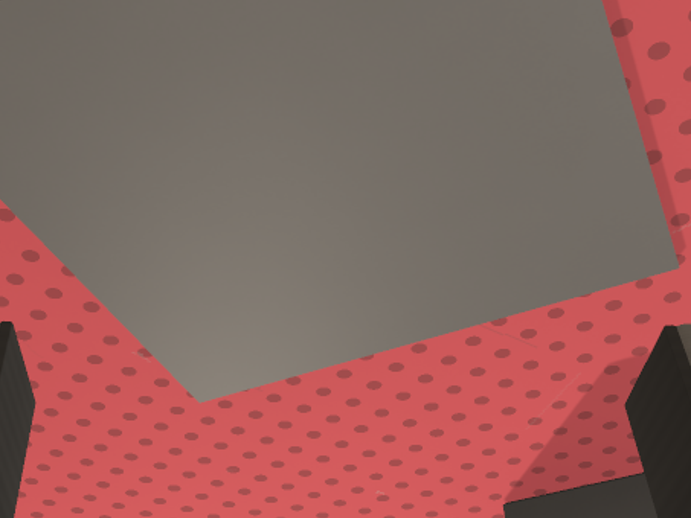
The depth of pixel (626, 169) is 17.7 centimetres.
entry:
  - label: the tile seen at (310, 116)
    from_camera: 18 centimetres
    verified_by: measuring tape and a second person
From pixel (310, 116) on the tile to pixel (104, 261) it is 5.9 centimetres.
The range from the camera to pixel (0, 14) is 16 centimetres.
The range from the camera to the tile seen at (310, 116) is 18 centimetres.
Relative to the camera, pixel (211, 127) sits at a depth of 18.1 centimetres.
